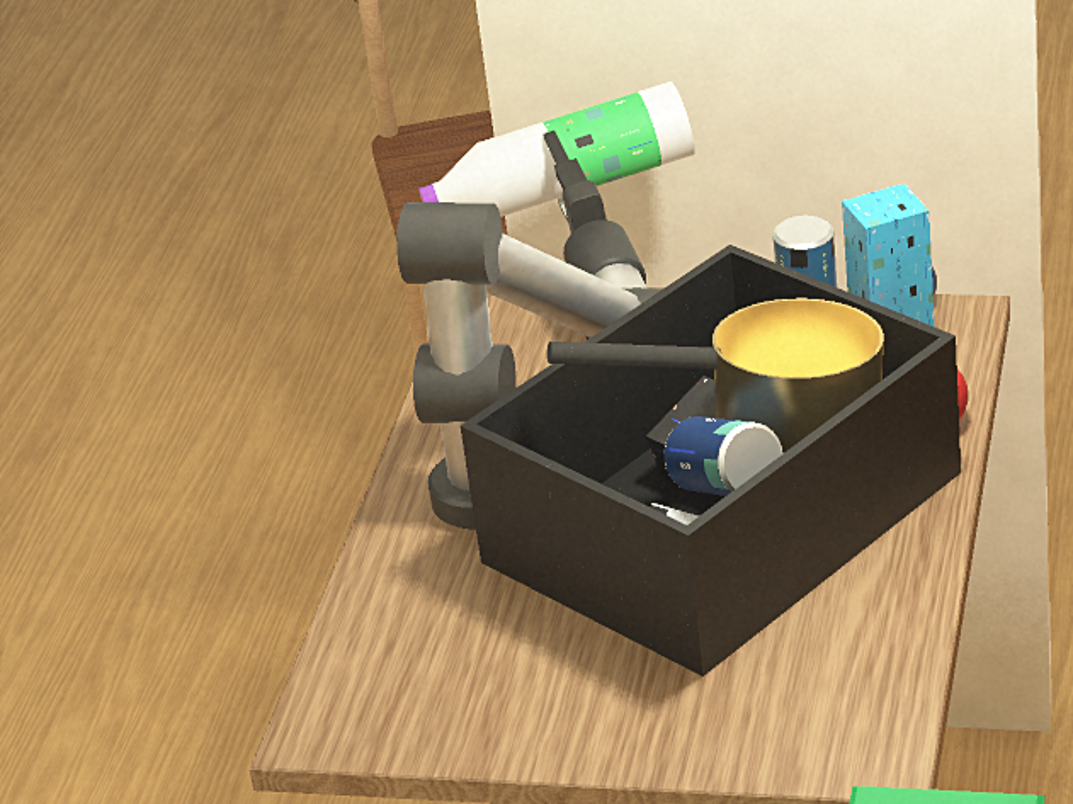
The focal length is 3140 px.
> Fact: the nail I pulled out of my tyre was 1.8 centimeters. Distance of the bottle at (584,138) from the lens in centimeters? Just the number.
354
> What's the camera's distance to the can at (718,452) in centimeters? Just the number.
300
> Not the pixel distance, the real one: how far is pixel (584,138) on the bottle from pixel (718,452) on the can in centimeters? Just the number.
65
